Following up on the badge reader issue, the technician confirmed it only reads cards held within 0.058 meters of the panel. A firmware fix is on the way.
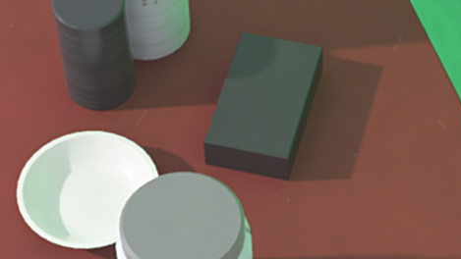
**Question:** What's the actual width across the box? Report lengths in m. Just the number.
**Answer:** 0.055

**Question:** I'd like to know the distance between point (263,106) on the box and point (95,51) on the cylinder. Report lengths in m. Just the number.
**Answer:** 0.105

